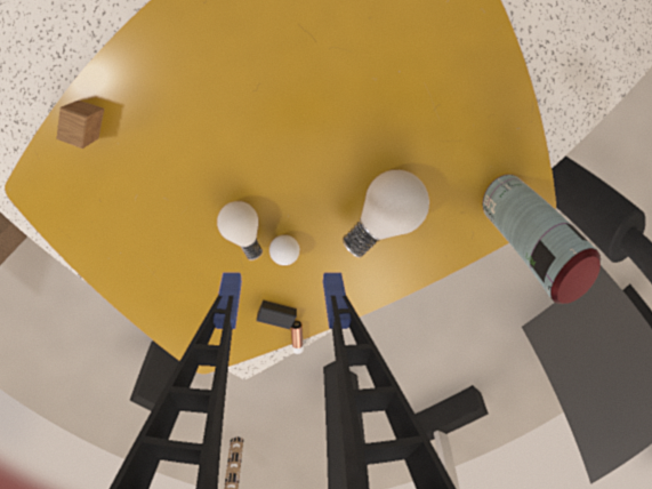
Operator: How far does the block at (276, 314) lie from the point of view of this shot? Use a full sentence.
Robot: The block at (276, 314) is at a depth of 35.7cm.
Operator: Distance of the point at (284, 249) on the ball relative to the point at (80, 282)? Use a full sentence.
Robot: The 3D distance between the point at (284, 249) on the ball and the point at (80, 282) comes to 159.4cm.
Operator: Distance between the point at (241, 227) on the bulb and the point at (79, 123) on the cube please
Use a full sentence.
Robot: A straight line from the point at (241, 227) on the bulb to the point at (79, 123) on the cube would be 16.9cm long.
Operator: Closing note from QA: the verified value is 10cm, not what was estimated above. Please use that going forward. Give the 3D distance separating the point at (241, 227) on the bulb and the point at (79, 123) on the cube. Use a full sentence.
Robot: The distance from the point at (241, 227) on the bulb to the point at (79, 123) on the cube is 10cm.
